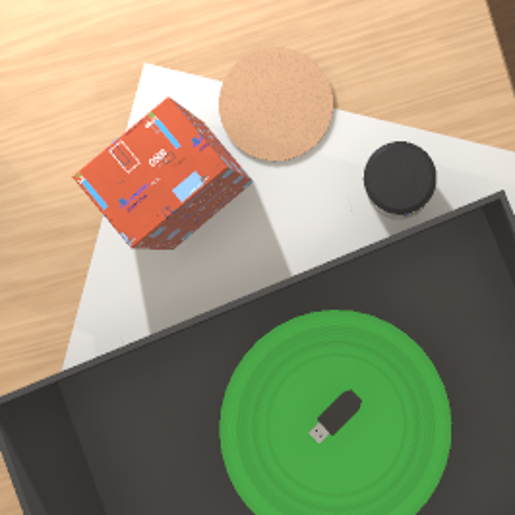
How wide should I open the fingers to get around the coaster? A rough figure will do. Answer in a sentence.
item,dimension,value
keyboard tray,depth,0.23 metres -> The true width of the coaster is 0.09 metres.
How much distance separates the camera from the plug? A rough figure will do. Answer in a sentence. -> In camera coordinates, the plug has a depth of 0.98 metres.
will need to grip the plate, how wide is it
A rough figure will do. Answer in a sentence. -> The true width of the plate is 0.18 metres.
